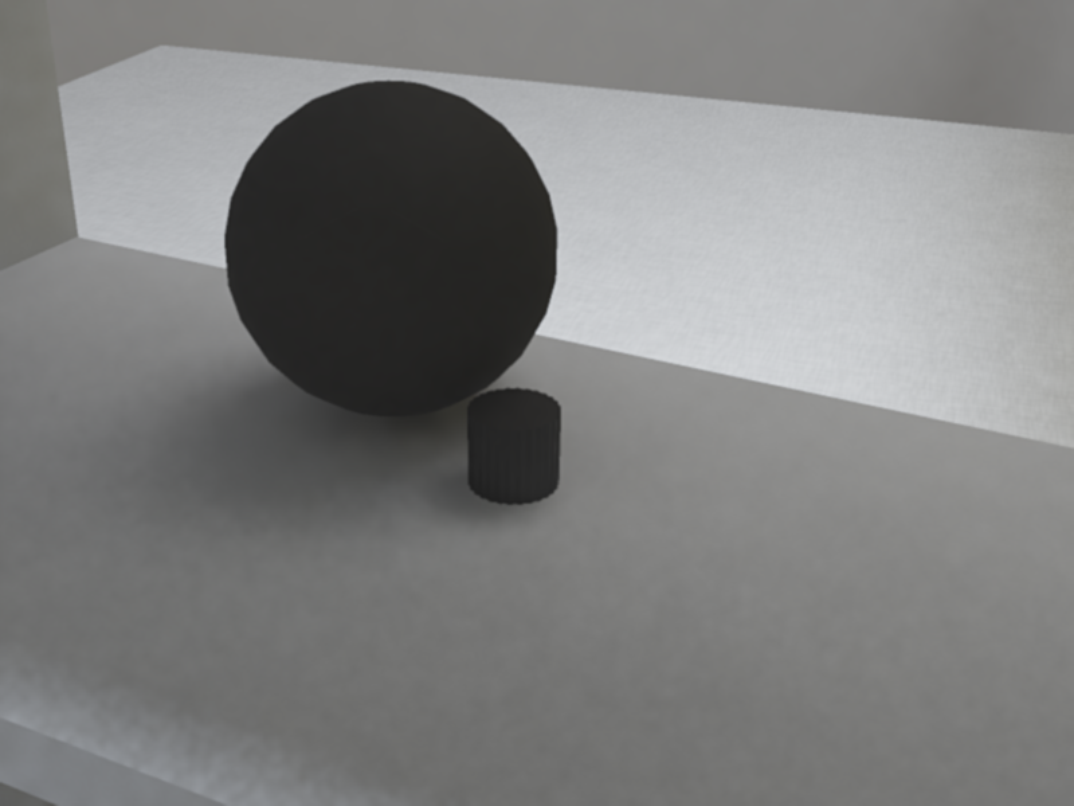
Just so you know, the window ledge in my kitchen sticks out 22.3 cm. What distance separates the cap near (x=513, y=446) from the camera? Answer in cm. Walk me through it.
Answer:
Actual size ≈ 1.7 cm
Edges: (467, 446), (559, 446)
Size in pixels = 559 − 467 = 92 px
Focal length ≈ 1420 px
Distance from the camera = focal length × actual size / size in pixels = 1420 × 1.7 / 92 = 26.2 cm
